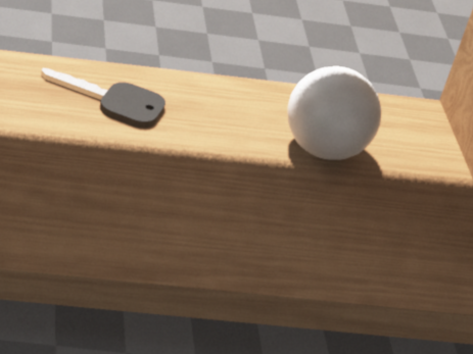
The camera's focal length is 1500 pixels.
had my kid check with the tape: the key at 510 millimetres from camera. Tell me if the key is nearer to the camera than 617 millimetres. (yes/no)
Yes.

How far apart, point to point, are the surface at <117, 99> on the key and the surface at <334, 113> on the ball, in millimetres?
74

